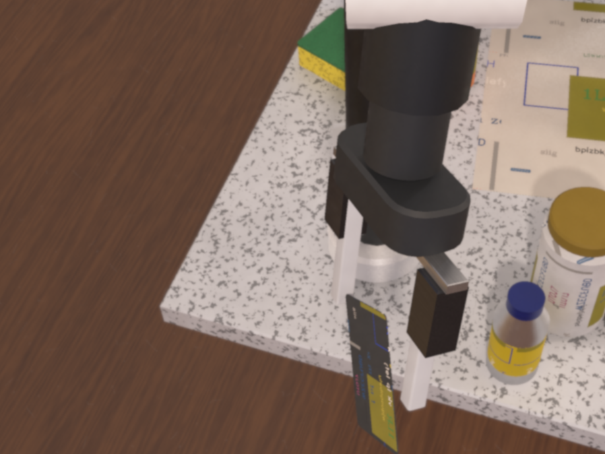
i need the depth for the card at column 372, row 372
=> 60.2 centimetres
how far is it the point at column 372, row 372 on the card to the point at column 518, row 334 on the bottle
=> 26 centimetres
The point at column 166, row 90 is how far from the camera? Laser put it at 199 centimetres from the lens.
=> 199 centimetres
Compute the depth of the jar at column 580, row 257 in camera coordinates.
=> 81.7 centimetres
